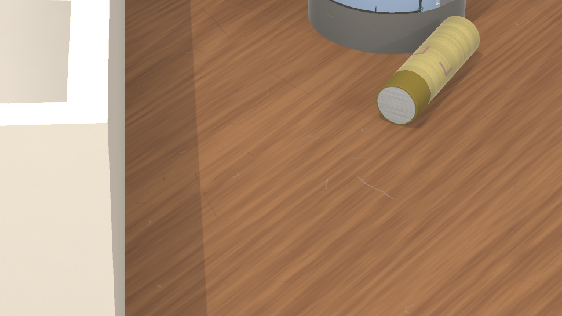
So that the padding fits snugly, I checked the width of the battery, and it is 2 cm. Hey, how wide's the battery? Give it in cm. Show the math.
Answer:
Physical size = 2.0 cm (as stated)
No estimate is needed, so the answer is 2.0 cm.
